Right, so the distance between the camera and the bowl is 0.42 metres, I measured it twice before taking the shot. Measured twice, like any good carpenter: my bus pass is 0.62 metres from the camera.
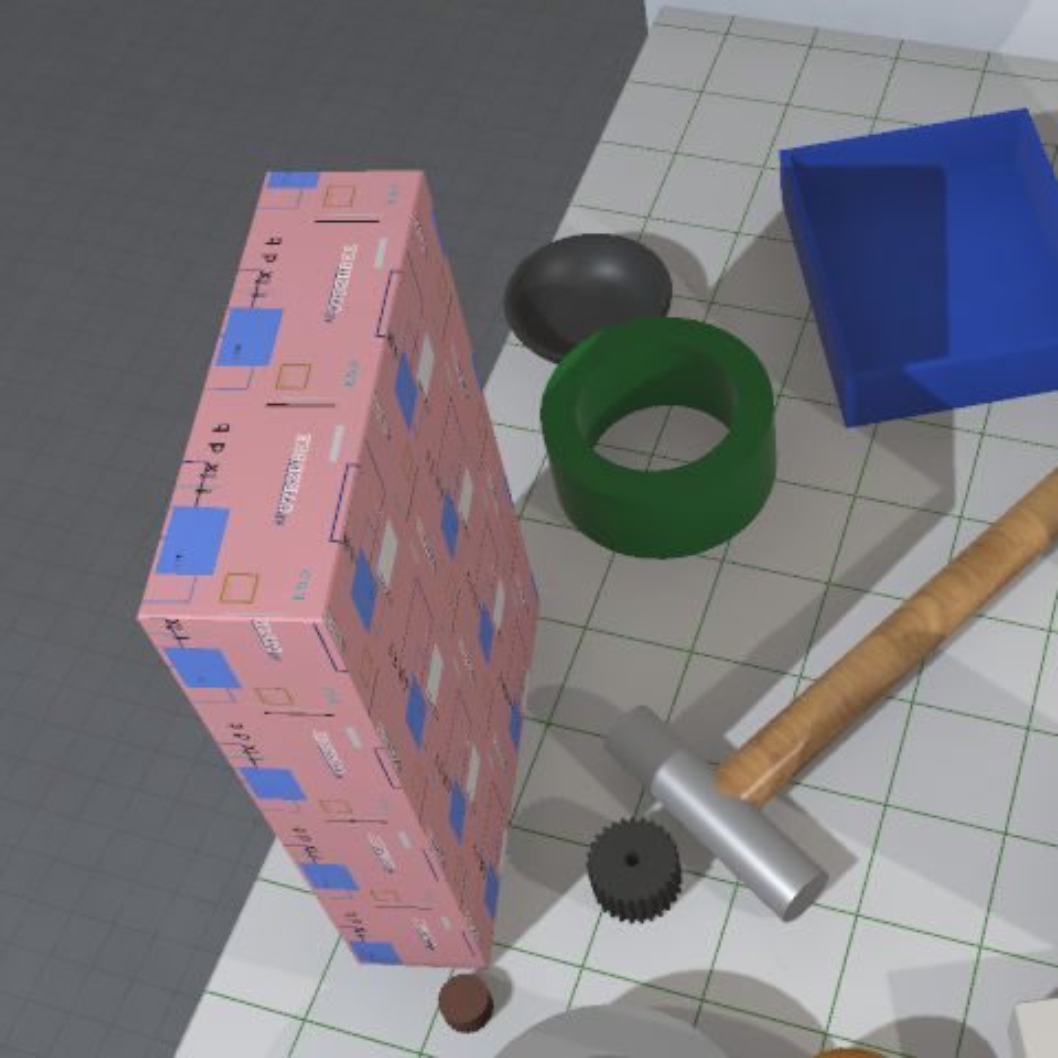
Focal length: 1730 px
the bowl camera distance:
0.42 metres
